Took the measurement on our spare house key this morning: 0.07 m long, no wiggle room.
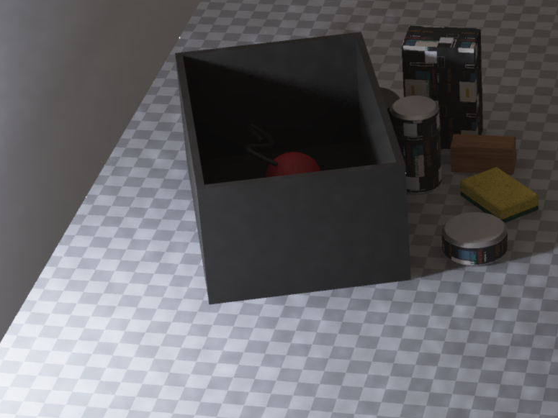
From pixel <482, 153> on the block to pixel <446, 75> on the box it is 0.12 m.
